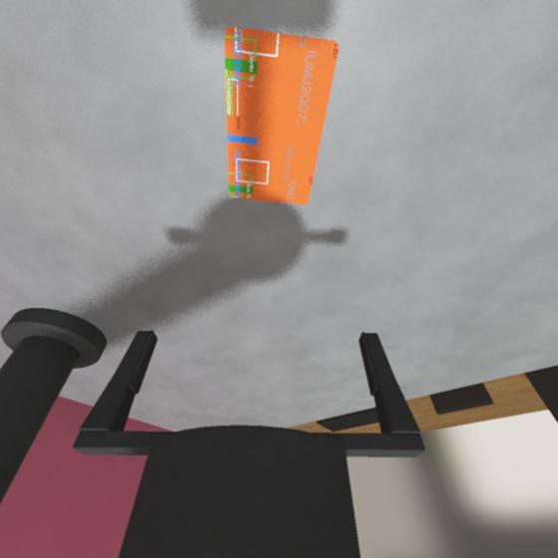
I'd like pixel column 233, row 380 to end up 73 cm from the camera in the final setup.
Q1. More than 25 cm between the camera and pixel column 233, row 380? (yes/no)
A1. Yes.

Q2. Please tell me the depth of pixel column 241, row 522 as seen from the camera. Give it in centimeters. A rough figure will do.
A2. 6 cm.

